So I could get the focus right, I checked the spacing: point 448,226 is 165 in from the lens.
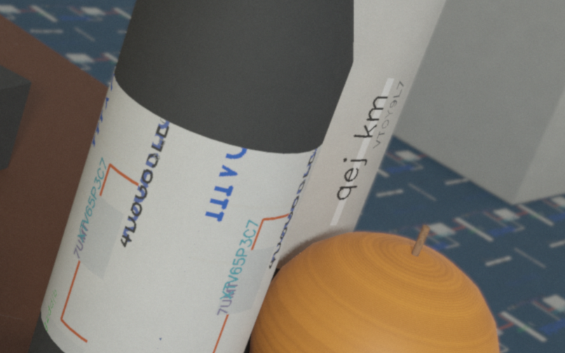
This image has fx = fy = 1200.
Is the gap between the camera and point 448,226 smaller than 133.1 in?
nope
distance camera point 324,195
22.8 in
